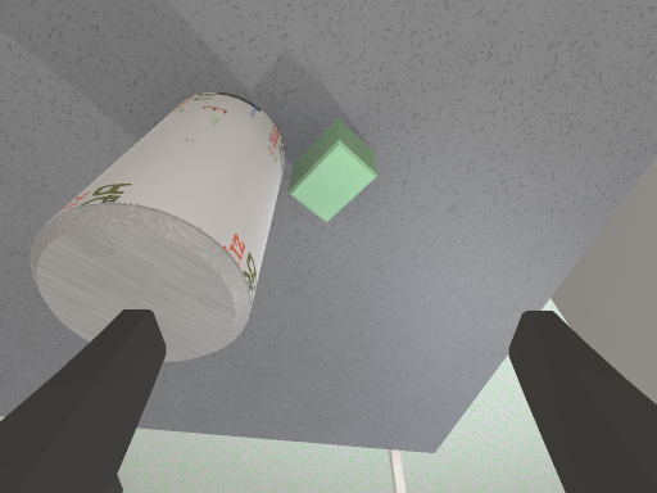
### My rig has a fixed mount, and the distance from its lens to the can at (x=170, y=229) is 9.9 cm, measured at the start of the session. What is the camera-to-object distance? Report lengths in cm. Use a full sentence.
The camera is separated from the can at (x=170, y=229) by 9.9 cm.

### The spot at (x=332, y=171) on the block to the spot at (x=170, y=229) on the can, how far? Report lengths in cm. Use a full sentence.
A string stretched from the spot at (x=332, y=171) on the block to the spot at (x=170, y=229) on the can would measure 9.9 cm.

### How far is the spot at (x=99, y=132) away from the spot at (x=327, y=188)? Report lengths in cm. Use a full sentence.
Measured point to point, the spot at (x=99, y=132) and the spot at (x=327, y=188) are 13.4 cm apart.

